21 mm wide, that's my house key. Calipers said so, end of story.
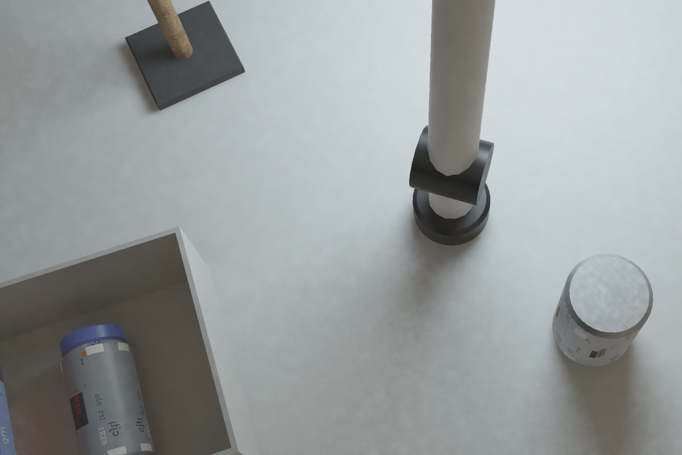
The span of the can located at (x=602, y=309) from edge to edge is 71 mm.
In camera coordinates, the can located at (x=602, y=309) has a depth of 822 mm.
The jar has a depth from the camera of 856 mm.
